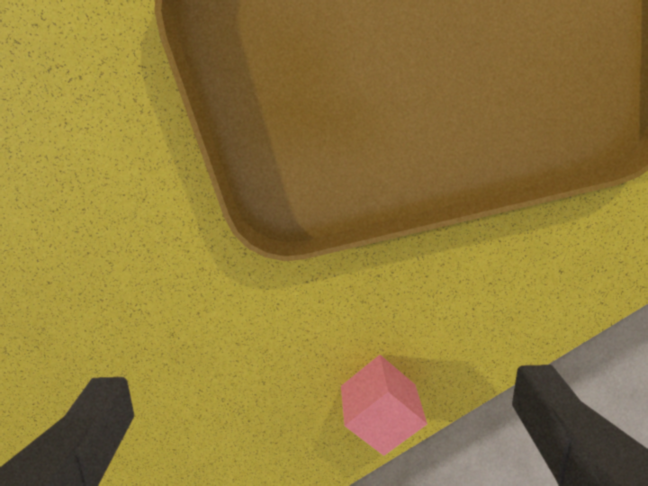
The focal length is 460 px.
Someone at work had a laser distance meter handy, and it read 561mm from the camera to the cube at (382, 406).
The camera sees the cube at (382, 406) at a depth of 561mm.
